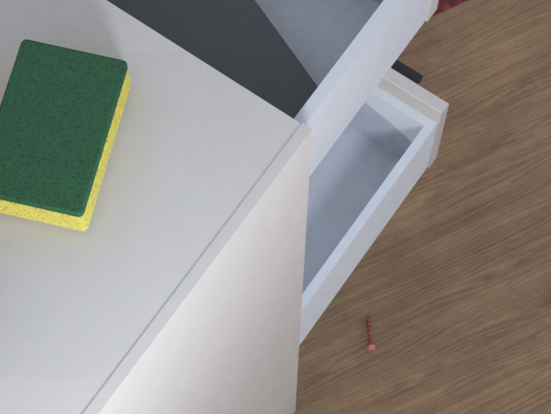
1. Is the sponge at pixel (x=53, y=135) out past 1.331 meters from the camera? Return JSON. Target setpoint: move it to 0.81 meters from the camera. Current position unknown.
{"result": false}
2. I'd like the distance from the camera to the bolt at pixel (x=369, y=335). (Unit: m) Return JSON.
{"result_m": 1.577}
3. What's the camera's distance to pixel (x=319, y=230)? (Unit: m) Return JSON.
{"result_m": 1.474}
